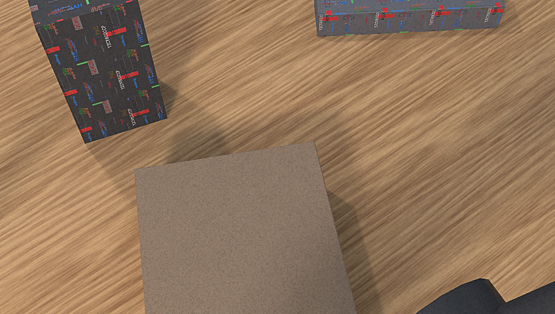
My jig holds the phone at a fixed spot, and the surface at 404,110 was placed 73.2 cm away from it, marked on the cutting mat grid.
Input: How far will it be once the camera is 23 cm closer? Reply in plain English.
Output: That would be 50.2 cm.
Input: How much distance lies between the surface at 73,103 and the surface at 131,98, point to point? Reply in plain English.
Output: Straight line: 5.5 cm.
